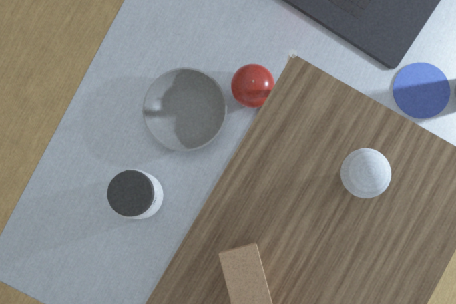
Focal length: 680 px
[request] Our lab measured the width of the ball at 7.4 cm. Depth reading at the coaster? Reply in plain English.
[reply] The range from the camera to the coaster is 150.3 cm.
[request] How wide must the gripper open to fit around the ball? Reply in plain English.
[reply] The true width of the ball is 7.4 cm.
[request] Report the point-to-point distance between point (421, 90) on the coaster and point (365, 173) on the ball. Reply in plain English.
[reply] As the crow flies, point (421, 90) on the coaster to point (365, 173) on the ball is 56.2 cm.
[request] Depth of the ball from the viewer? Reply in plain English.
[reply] The ball is at a depth of 100.5 cm.
